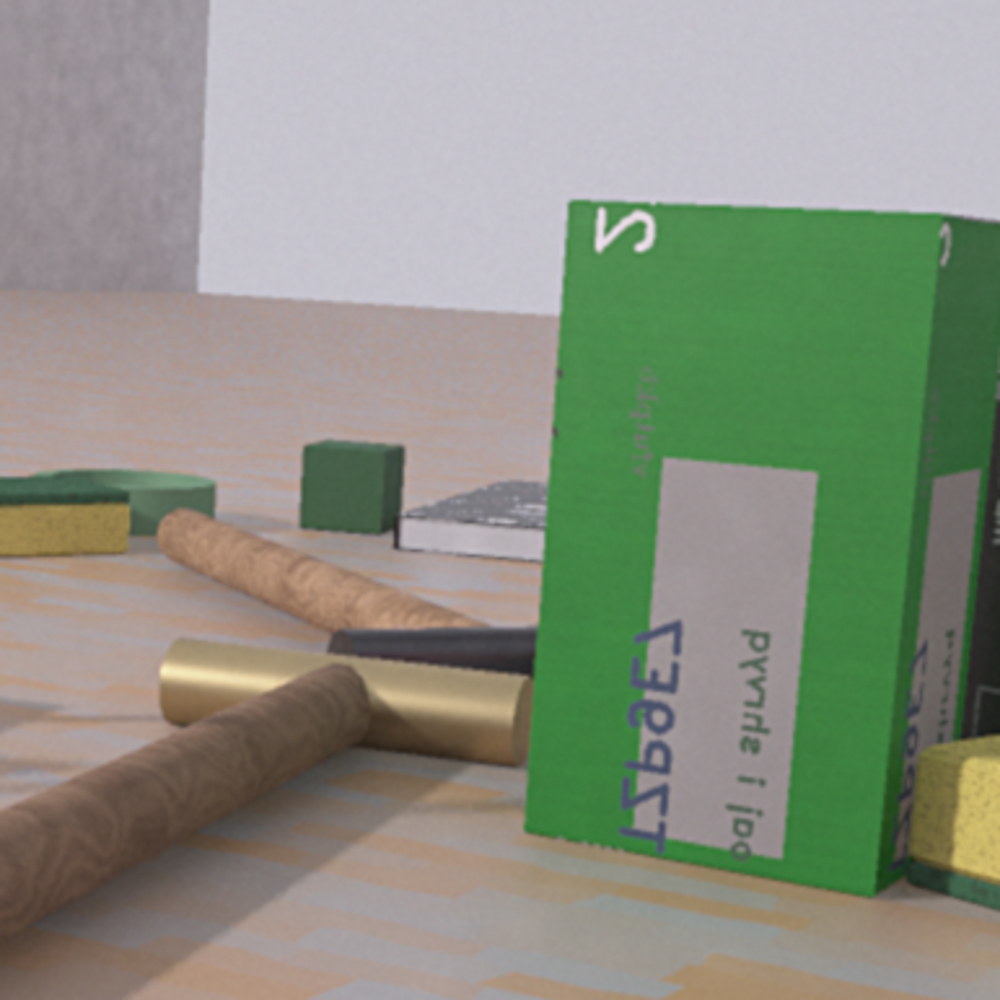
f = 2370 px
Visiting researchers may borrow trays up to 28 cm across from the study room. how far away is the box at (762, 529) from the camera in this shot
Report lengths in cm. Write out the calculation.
Real size ~ 16.0 cm
Opposite edges: (722, 869), (792, 207)
Size in the image = sqrt((792 - 722)**2 + (869 - 207)**2) = 666 px
Depth = focal length * real size / size in the image = 2370 * 16.0 / 666 = 56.9 cm
